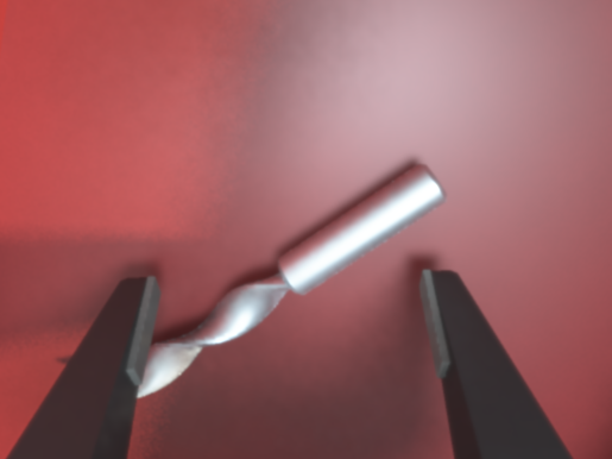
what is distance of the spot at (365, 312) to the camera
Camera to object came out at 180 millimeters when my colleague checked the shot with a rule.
180 millimeters
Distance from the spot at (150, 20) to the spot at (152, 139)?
approx. 34 millimeters
